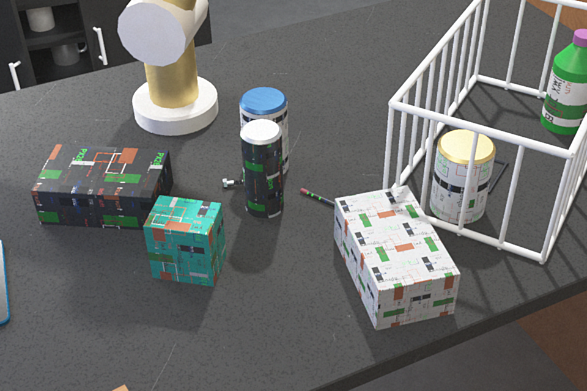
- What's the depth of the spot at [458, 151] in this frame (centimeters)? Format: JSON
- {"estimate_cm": 99}
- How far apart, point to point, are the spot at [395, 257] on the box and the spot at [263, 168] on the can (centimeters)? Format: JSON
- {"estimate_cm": 21}
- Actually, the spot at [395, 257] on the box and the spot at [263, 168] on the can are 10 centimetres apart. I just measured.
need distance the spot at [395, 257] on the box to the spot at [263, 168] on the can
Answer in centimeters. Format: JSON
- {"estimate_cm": 10}
